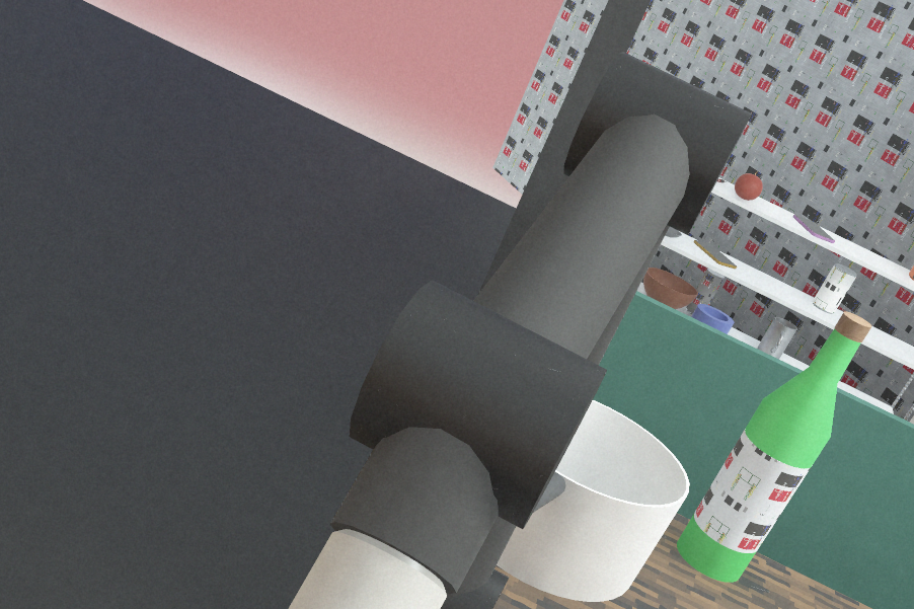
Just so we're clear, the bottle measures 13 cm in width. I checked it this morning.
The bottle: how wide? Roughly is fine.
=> 13 cm.
